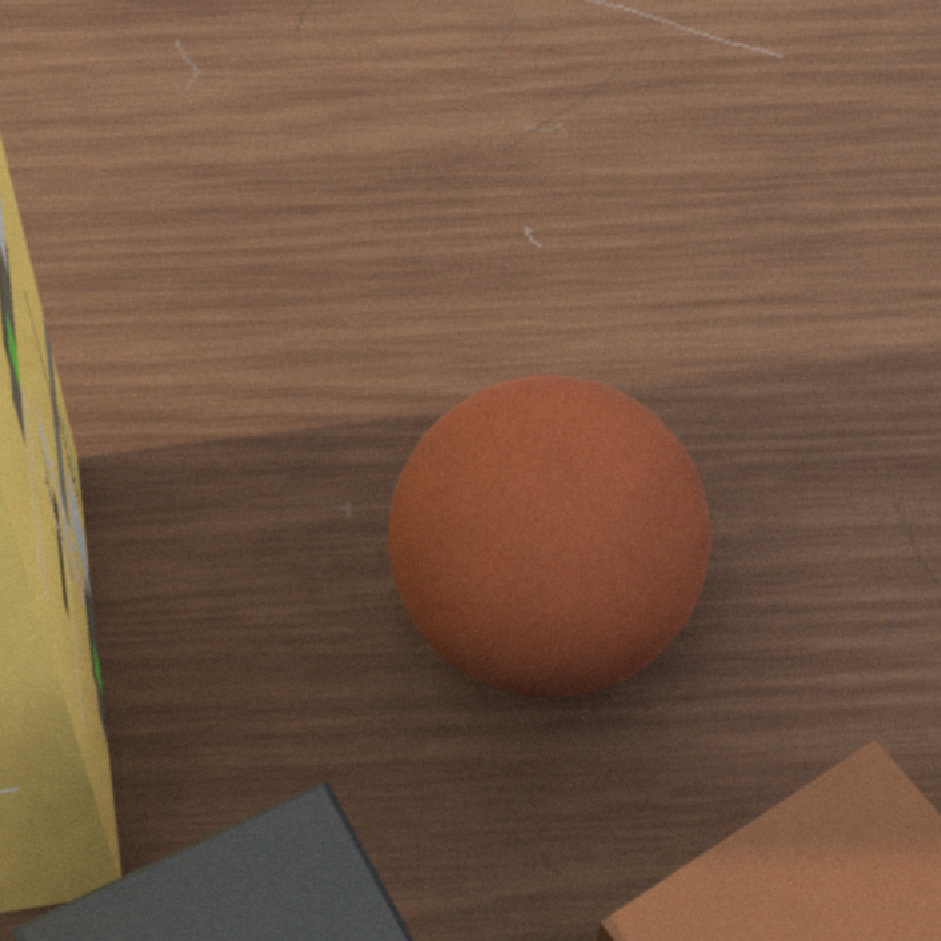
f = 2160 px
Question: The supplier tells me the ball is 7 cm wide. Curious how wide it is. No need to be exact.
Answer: 7 cm

